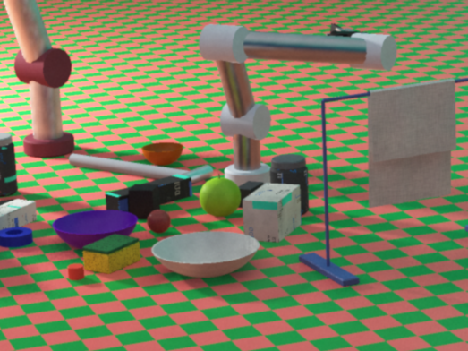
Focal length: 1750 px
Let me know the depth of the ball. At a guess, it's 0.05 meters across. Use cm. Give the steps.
True size ≈ 4.2 cm
Opposite edges: (150, 229), (167, 213)
Apparent size = √((167 − 150)² + (229 − 213)²) = 23 px
Depth = focal length × true size ÷ apparent size = 1750 × 4.2 ÷ 23 = 319.6 cm
